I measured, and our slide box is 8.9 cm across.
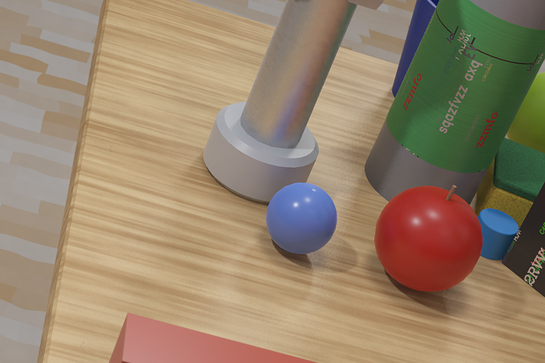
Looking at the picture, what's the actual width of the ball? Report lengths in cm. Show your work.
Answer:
Depth ≈ 89.5 cm
Endpoints: (266, 214), (336, 222)
Apparent size = sqrt((336 - 266)^2 + (222 - 214)^2) = 70 px
Focal length ≈ 1510 px
True size = depth * apparent size / focal length = 89.5 * 70 / 1510 = 4.1 cm
